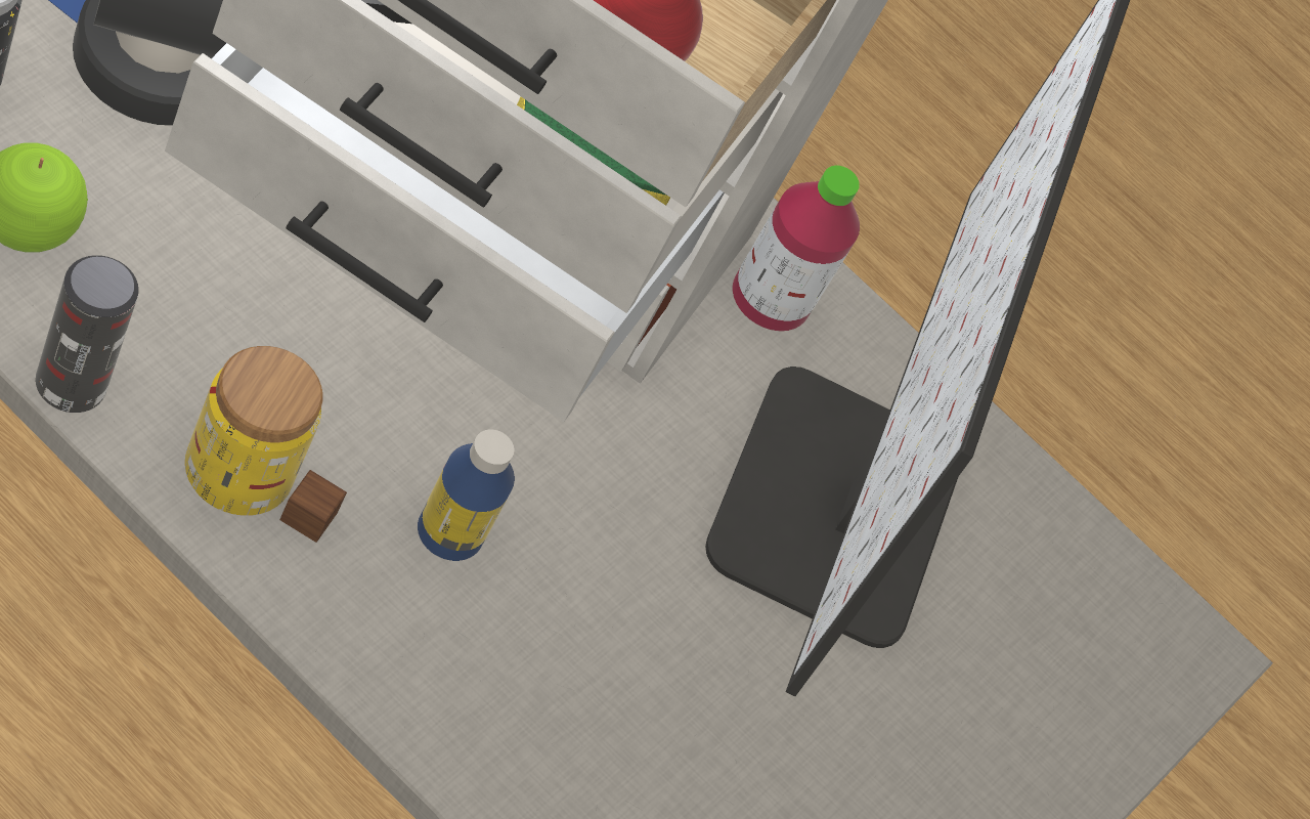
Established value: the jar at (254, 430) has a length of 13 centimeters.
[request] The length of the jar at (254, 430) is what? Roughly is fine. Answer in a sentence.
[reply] It's 13 centimeters.
